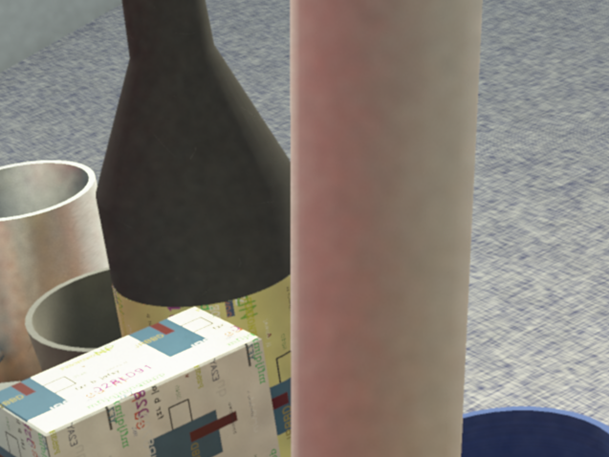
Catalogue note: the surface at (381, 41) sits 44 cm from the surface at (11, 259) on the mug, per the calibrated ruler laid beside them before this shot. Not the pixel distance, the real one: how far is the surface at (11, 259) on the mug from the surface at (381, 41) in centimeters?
44 cm.
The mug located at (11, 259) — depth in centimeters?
71.2 cm.
